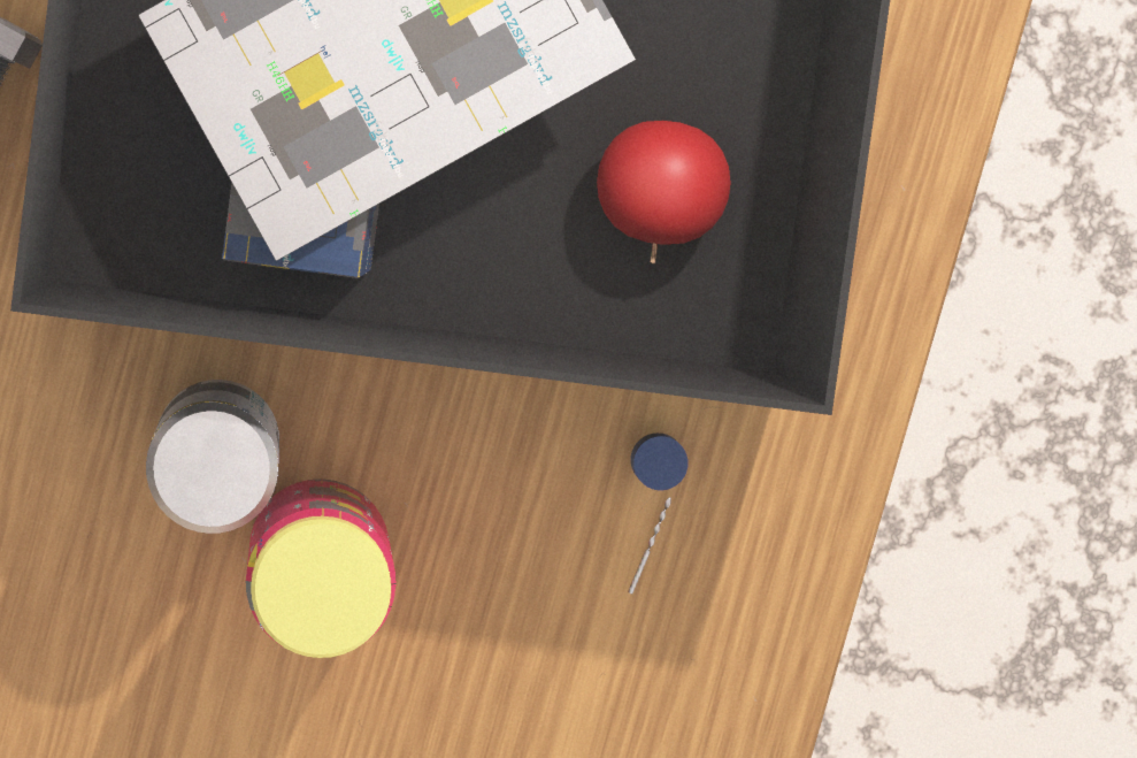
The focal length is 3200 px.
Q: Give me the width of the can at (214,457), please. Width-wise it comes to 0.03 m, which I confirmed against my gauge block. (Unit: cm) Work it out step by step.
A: Real size = 3.0 cm (from the question)
Answer: 3.0 cm
